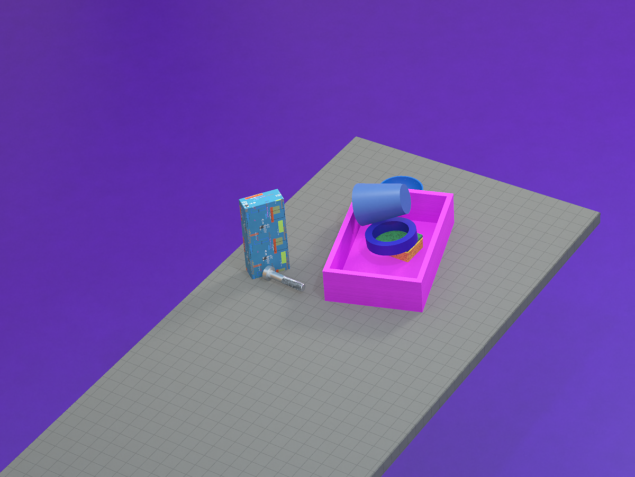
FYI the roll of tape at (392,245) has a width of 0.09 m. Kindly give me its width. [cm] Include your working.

True size ≈ 9.0 cm, as given
No estimate is needed, so the answer is 9.0 cm.
